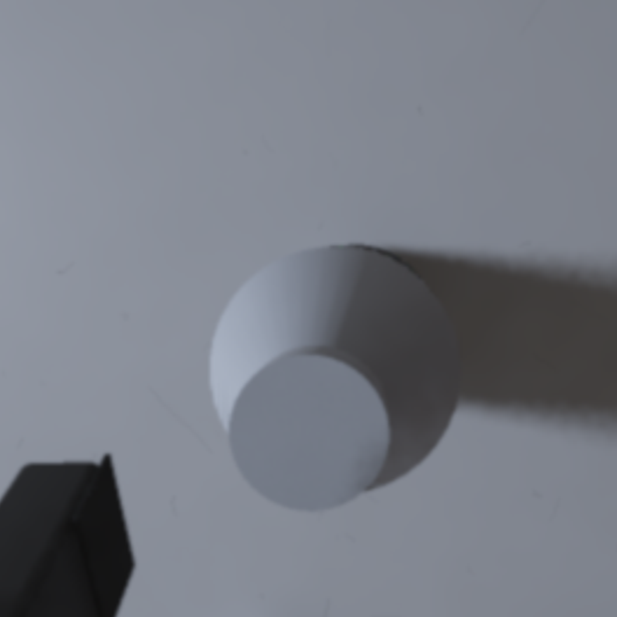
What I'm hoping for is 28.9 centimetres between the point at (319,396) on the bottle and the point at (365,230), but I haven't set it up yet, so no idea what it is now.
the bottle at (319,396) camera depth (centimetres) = 14
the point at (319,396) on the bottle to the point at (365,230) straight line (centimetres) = 22.1
